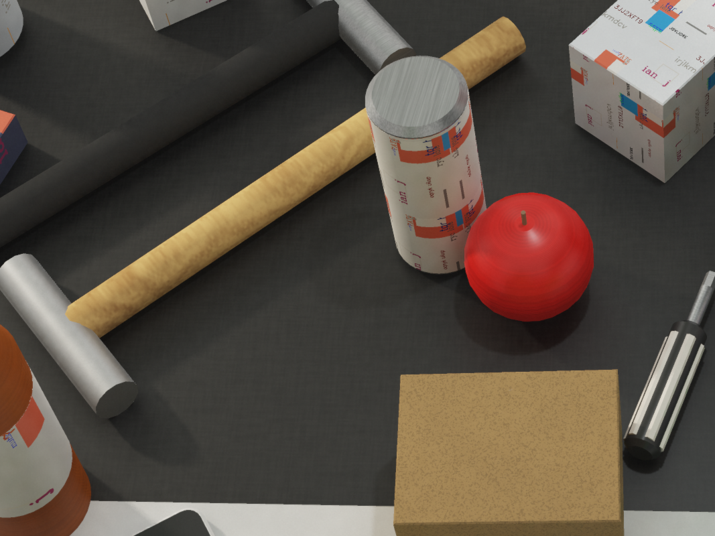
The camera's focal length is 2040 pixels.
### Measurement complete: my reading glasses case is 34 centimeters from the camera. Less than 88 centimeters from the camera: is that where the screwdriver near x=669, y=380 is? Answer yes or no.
No

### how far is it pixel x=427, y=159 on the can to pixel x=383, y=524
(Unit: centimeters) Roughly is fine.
About 19 centimeters

